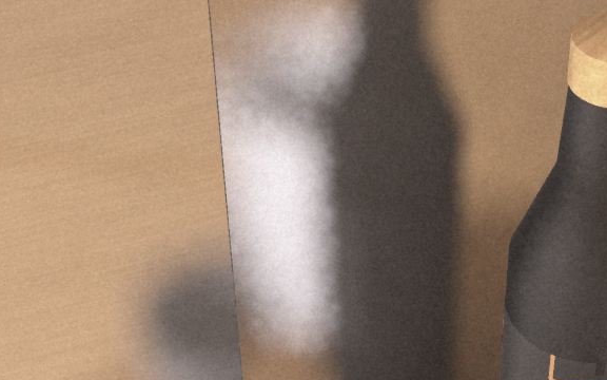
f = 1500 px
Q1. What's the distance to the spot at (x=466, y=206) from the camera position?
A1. ~0.555 m.

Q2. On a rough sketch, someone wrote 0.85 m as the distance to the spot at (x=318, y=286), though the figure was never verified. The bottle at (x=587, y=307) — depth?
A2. ~0.504 m.

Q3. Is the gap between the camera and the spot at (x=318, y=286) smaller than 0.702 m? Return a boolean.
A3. True

